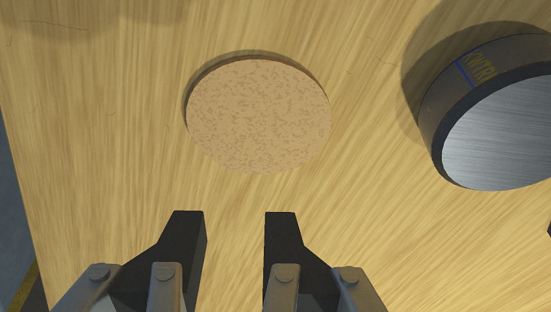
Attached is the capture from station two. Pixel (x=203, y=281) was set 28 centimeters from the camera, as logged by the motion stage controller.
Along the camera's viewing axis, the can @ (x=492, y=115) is 13.8 centimeters out.
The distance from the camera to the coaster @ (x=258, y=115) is 16.9 centimeters.
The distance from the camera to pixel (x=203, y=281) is 28 centimeters.
